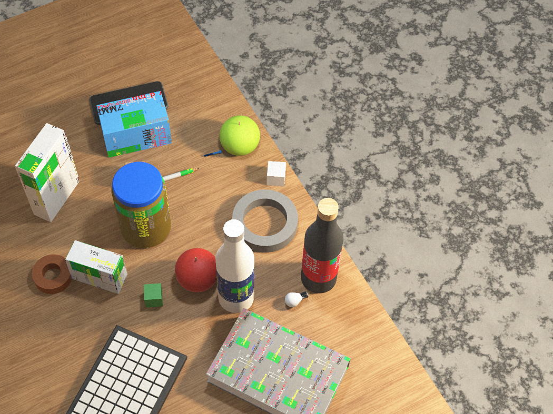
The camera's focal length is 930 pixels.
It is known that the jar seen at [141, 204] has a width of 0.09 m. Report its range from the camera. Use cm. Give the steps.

Actual span ≈ 9.0 cm, as given
Edge pixels: (115, 211), (167, 198)
Span in pixels = √((167 − 115)² + (211 − 198)²) = 54 px
Depth = focal length × actual span ÷ span in pixels = 930 × 9.0 ÷ 54 = 155.0 cm
